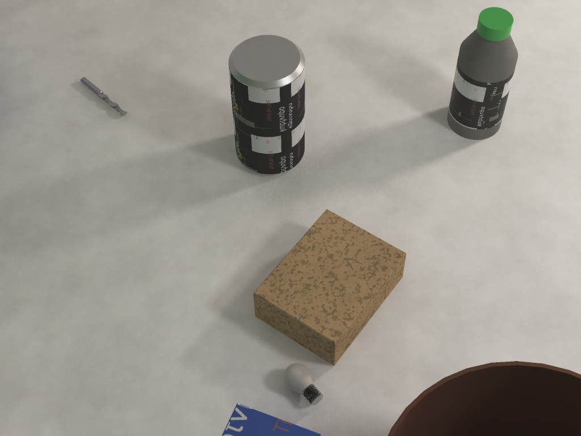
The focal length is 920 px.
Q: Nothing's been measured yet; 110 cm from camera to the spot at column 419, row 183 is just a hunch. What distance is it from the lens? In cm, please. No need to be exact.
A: roughly 86 cm
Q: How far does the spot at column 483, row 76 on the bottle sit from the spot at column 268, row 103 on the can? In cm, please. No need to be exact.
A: roughly 20 cm
